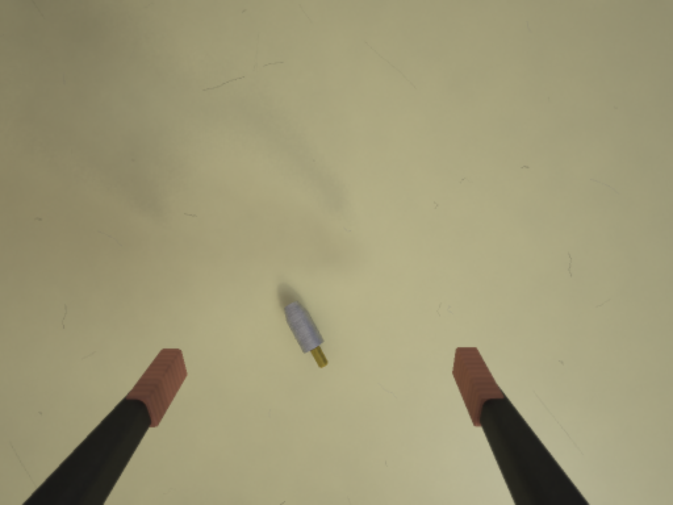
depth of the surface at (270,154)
19.5 cm
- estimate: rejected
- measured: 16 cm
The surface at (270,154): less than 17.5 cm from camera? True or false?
true
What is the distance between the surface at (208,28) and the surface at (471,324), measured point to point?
19 cm
